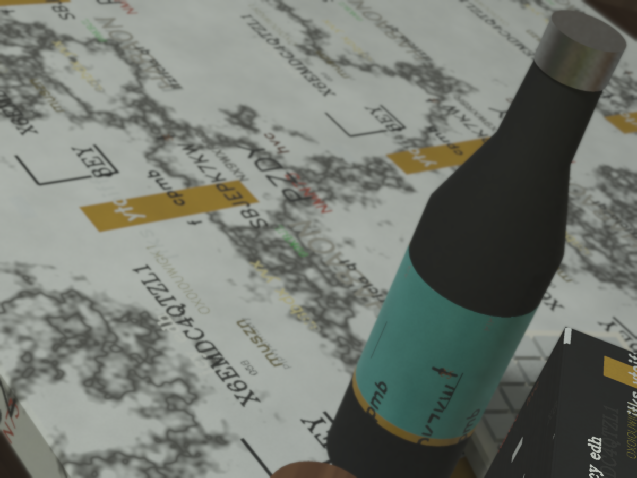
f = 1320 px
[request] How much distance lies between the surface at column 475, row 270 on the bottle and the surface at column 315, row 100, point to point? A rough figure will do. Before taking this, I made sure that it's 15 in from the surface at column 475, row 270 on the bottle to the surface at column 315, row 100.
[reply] 15 in.
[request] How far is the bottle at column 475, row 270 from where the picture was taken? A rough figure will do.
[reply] About 21 in.
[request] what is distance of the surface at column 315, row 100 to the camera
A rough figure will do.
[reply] About 35 in.
